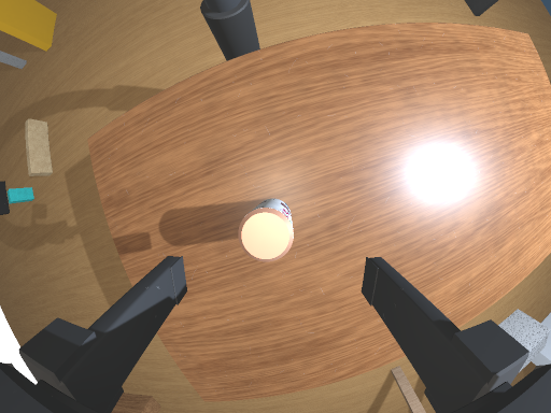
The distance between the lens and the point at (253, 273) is 36.1 cm.
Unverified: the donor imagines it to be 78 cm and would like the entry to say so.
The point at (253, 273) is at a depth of 36.1 cm.
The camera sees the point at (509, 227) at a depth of 33 cm.
